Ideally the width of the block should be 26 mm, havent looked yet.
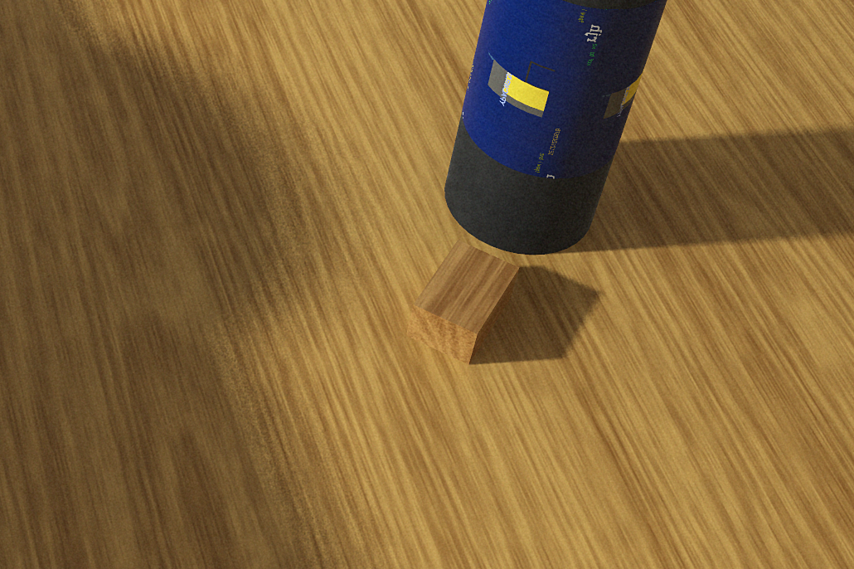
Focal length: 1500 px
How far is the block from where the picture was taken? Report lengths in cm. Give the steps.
True size ≈ 2.7 cm
Endpoints: (429, 281), (495, 321)
Size in pixels = √((495 - 429)² + (321 - 281)²) = 77 px
Distance = focal length × true size / size in pixels = 1500 × 2.7 / 77 = 52.6 cm
